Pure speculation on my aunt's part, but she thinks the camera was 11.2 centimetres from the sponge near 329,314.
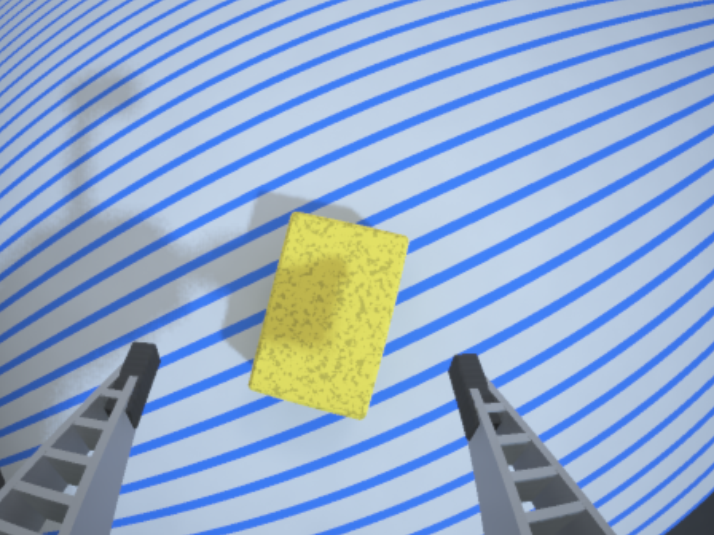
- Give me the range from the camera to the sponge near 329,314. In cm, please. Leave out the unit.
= 17.8
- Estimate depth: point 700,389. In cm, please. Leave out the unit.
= 20.6
